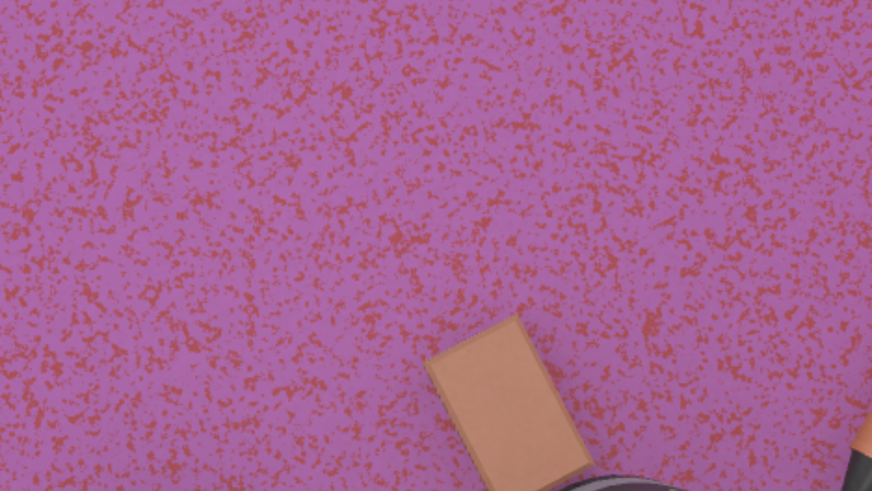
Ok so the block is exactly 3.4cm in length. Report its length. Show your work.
Actual size = 3.4 cm (your figure)
Answer: 3.4 cm
